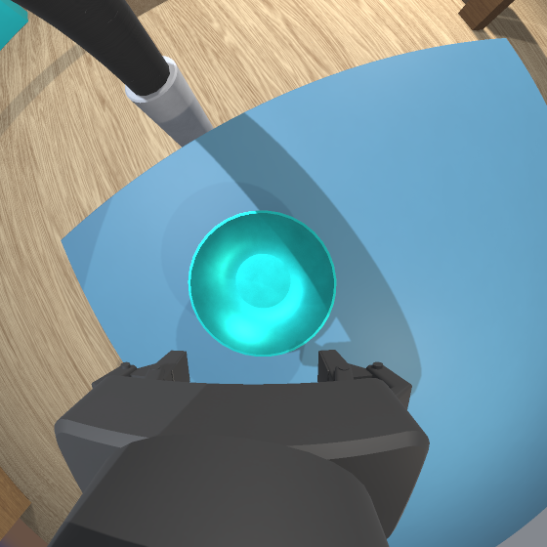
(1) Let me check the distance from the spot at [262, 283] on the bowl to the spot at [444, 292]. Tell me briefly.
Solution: That's roughly 0.282 m.
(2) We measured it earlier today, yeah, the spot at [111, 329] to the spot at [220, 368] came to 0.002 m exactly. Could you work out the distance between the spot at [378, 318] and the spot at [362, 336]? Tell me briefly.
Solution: 0.034 m
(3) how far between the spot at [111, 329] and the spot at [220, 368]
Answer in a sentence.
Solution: About 0.187 m, going by the photo. Is 0.002 m a typo?
